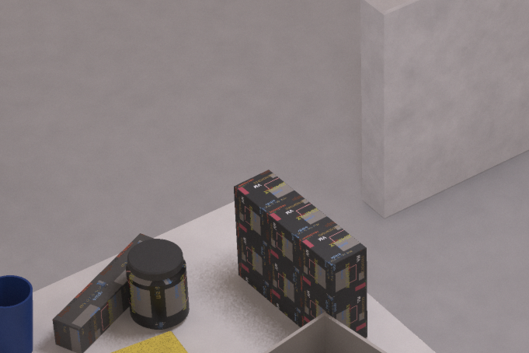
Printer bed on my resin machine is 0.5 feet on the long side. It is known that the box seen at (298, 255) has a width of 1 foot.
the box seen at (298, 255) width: 1 foot.
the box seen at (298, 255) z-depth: 13.1 feet.
